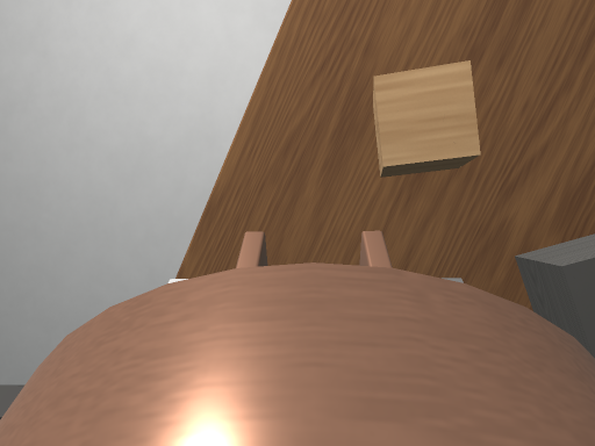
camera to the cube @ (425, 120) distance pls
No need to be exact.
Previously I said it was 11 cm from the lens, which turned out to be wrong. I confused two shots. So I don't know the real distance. 20 cm
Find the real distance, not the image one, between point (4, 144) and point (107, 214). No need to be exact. 35 cm
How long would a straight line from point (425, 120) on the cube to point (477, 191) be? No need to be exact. 7 cm
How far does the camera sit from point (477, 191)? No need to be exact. 24 cm
